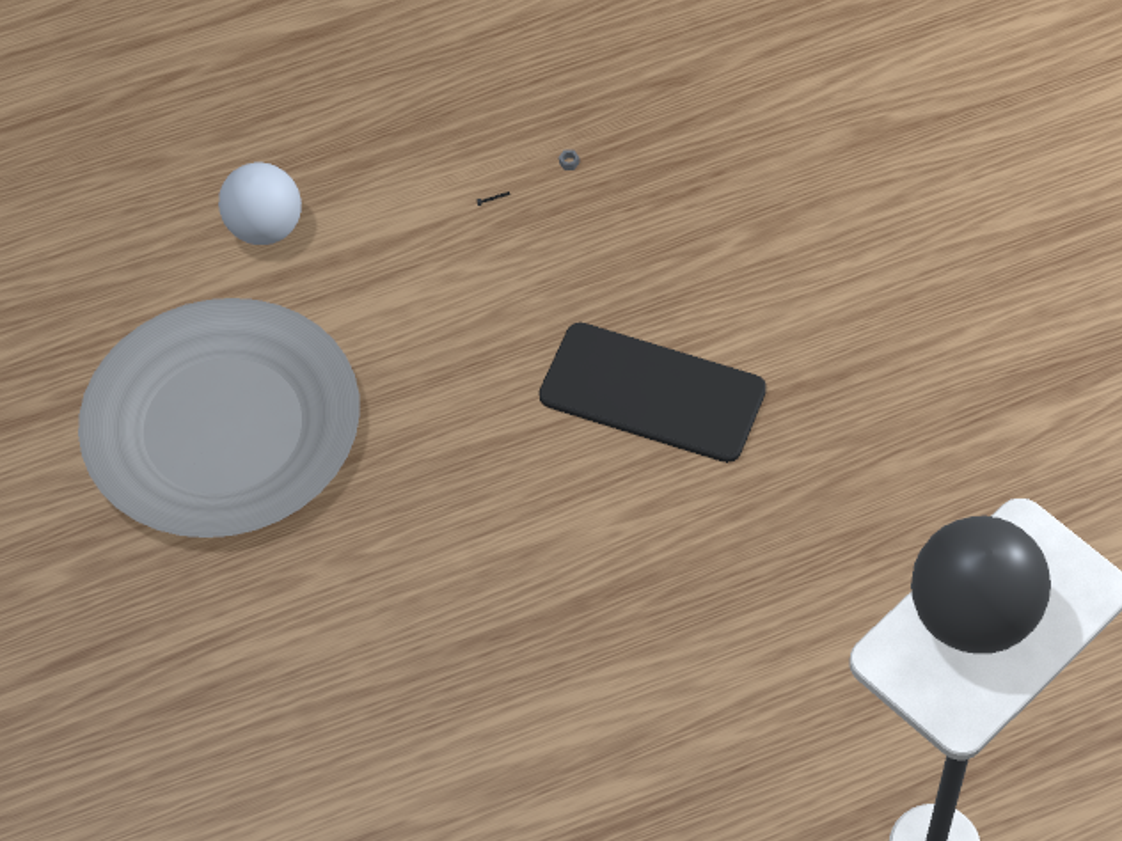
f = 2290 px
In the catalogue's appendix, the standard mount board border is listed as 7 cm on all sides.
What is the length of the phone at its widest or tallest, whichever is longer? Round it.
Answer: 15 cm
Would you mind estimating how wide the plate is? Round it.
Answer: 19 cm
